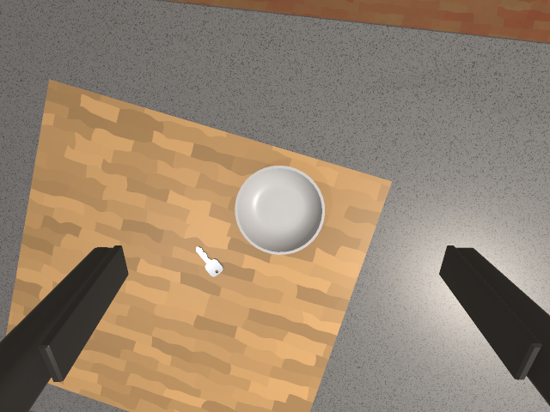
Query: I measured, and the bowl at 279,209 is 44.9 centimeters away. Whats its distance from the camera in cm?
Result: 44.9 centimeters
